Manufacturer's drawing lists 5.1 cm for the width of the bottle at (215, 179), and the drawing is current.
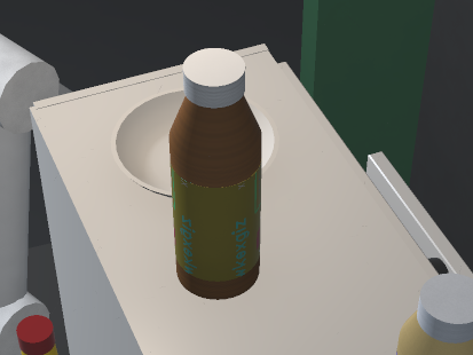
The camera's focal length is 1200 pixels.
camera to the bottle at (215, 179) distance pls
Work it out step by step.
Physical size = 5.1 cm (from the question)
Opposite edges: (171, 174), (260, 174)
Size in the image = 260 - 171 = 89 px
Distance from the camera = focal length · physical size / size in the image = 1200 · 5.1 / 89 = 68.8 cm
